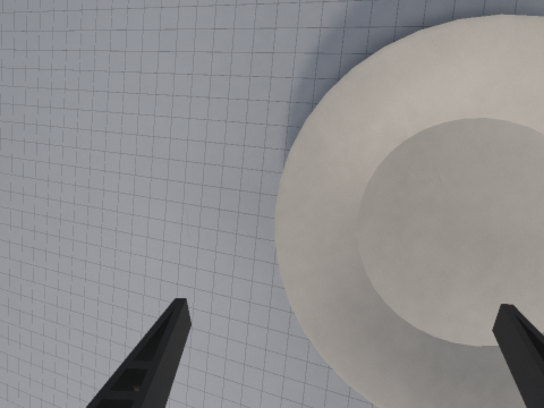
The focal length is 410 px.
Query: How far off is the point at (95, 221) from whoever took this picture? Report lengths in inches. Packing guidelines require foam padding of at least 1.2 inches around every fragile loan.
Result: 12.6 inches
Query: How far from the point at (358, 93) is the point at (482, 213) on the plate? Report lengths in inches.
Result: 3.5 inches
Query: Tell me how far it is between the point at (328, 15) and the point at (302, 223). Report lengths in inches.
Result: 4.7 inches
